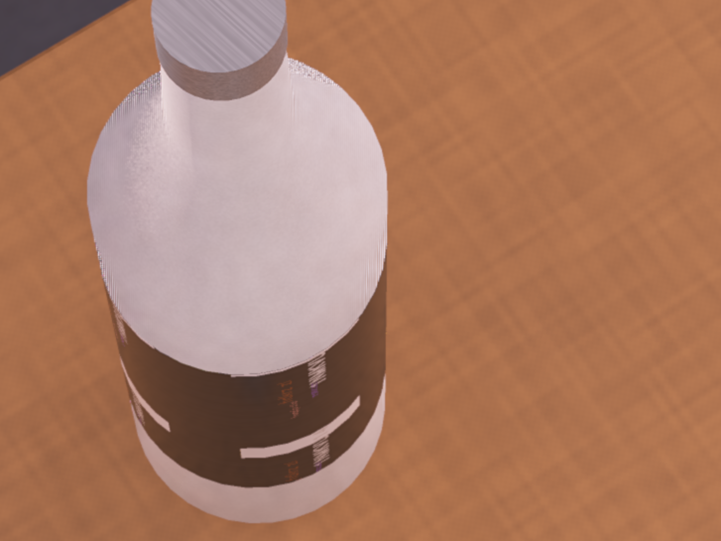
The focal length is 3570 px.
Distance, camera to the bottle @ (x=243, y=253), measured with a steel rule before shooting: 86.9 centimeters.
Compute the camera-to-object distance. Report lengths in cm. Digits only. 86.9
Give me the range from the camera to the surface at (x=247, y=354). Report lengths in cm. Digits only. 90.9
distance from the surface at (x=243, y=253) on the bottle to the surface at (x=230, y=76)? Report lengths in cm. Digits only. 8.6
